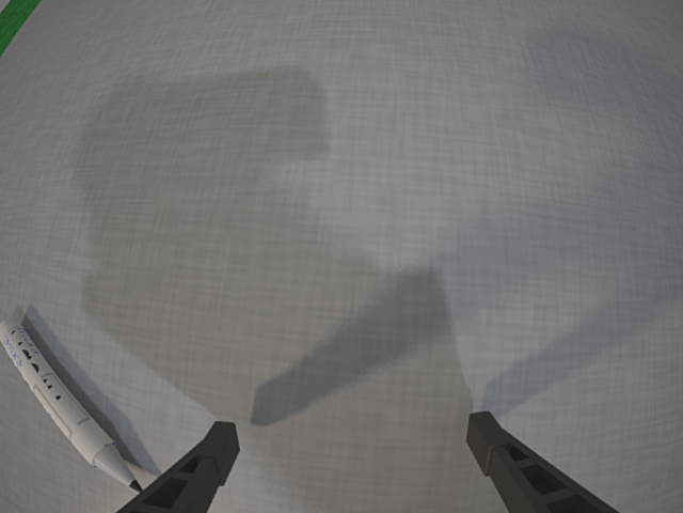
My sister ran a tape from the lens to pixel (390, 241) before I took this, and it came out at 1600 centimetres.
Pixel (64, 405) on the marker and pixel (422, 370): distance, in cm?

13.3 centimetres.

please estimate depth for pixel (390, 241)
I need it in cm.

It looks closer to 11.8 centimetres, so I'd double-check that 1600 centimetres.

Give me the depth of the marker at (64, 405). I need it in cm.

9.8 centimetres.

